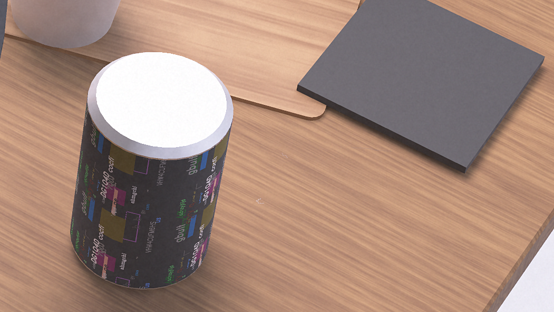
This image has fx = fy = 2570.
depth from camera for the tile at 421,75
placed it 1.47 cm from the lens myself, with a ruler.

I think there's been a mix-up: it looks like 1.47 m, not 1.47 cm.

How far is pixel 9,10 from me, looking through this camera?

approx. 1.47 m

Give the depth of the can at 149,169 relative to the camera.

approx. 1.27 m

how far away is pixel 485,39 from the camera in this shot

approx. 1.5 m

